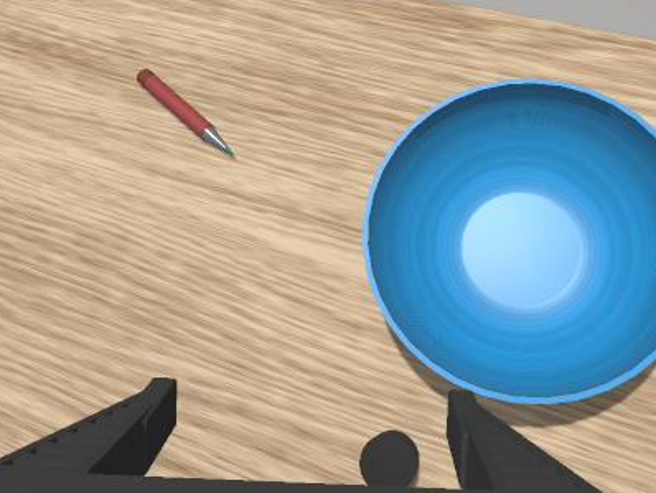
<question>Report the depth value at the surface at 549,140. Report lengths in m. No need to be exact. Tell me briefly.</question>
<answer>It's roughly 0.36 meters from the lens.</answer>
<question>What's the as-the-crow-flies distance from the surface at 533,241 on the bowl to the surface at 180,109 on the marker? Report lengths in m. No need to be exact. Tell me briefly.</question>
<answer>Roughly 0.25 meters in a straight line.</answer>
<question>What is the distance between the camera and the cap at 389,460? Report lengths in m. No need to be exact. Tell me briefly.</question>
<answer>I'd say 0.35 meters.</answer>
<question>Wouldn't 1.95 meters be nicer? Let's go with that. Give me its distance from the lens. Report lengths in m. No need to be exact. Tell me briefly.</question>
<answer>Roughly 0.35 meters from the viewpoint.</answer>
